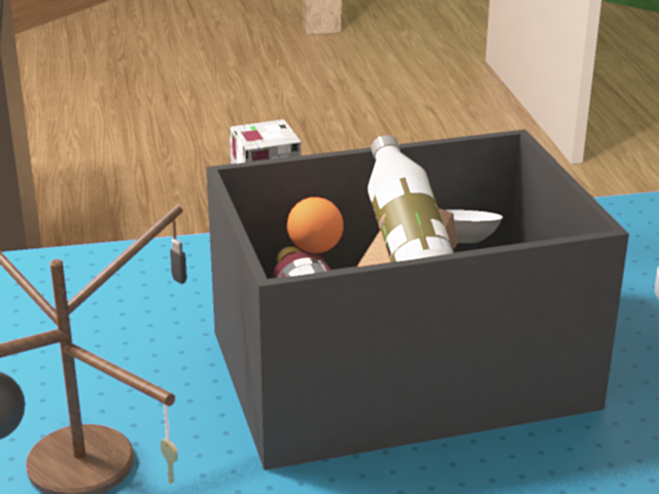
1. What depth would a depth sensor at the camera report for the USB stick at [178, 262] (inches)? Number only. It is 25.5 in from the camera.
25.5
